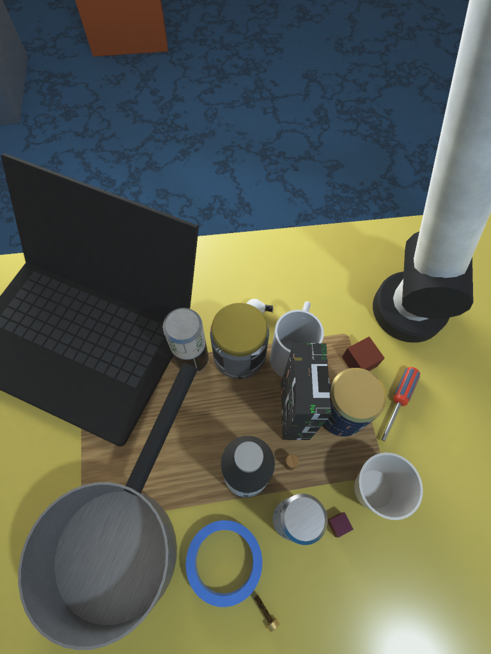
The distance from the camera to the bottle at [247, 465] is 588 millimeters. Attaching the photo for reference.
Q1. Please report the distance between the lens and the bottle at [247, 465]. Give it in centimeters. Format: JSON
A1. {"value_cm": 58.8}

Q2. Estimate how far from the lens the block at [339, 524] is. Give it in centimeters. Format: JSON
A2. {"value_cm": 76.9}

